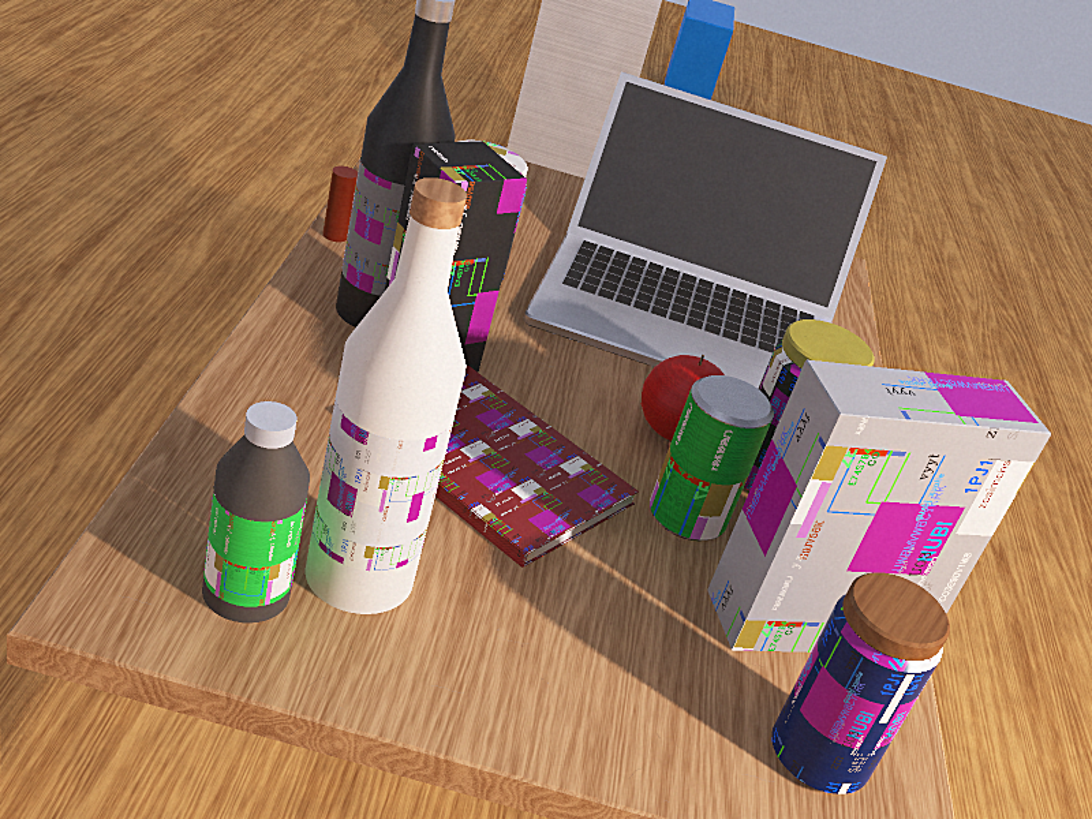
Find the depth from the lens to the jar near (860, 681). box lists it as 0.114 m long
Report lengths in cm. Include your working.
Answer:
Real size = 11.4 cm (from the question)
Opposite edges: (809, 785), (913, 582)
Apparent size = sqrt((913 - 809)^2 + (785 - 582)^2) = 228 px
Focal length: about 1240 px
Depth = focal length * real size / apparent size = 1240 * 11.4 / 228 = 62.0 cm
